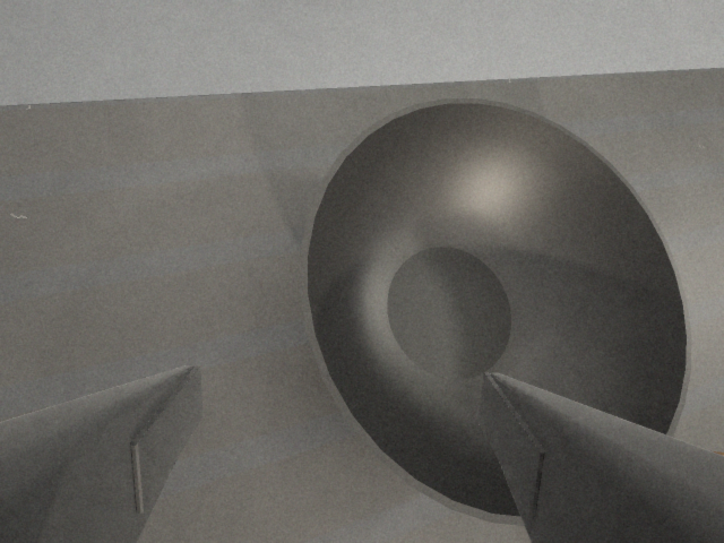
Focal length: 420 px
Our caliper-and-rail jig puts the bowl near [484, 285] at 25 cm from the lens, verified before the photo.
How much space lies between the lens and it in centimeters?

25 cm

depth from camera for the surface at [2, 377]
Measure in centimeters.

18.1 cm

